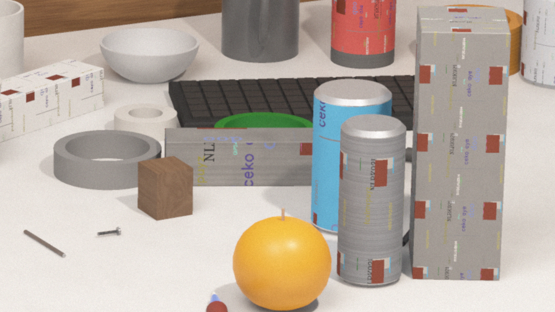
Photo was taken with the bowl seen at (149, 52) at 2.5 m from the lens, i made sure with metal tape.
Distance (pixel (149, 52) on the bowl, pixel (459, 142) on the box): 0.5 m
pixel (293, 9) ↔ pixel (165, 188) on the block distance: 0.4 m
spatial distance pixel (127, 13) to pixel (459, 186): 0.6 m
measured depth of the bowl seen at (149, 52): 2.5 m
